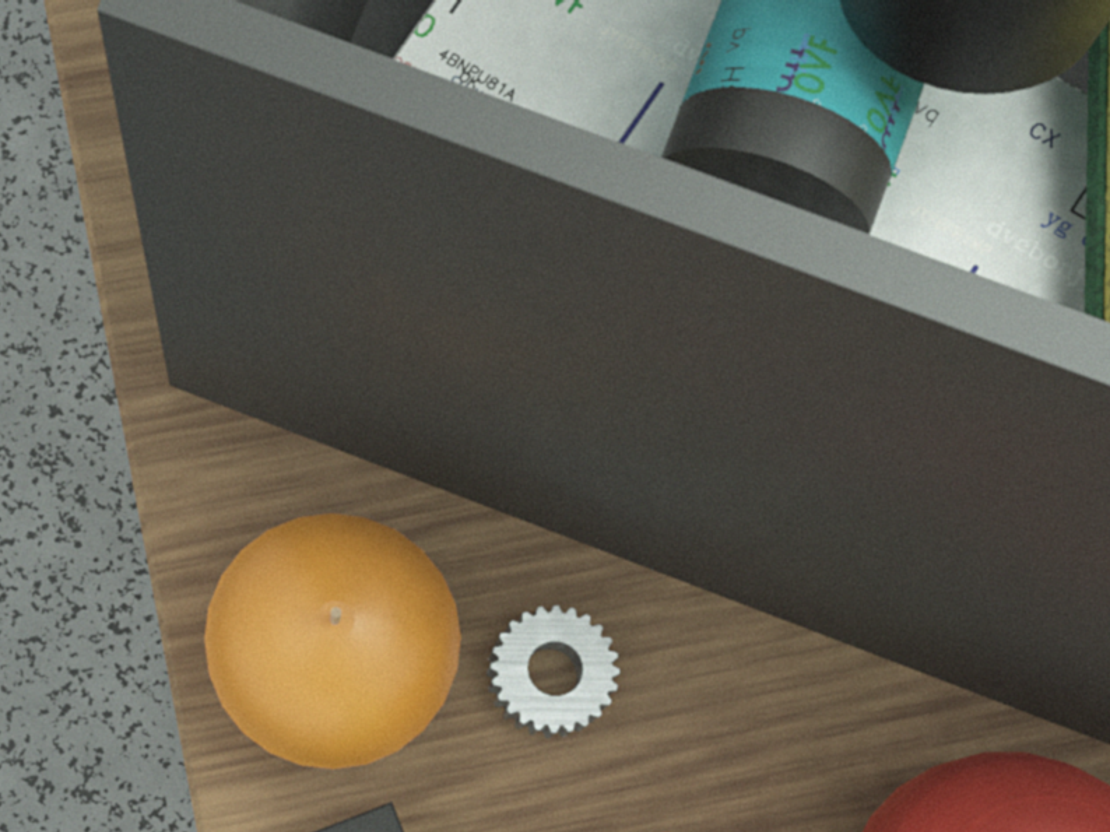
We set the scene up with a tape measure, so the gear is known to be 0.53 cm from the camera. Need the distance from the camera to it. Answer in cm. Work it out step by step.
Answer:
0.53 cm can't be right, so I'll go by the picture.
Physical size: about 3.2 cm
Edge pixels: (503, 634), (600, 709)
Apparent size = sqrt((600 - 503)^2 + (709 - 634)^2) = 123 px
Focal length: about 2060 px
Distance from the camera = focal length * physical size / apparent size = 2060 * 3.2 / 123 = 53.6 cm
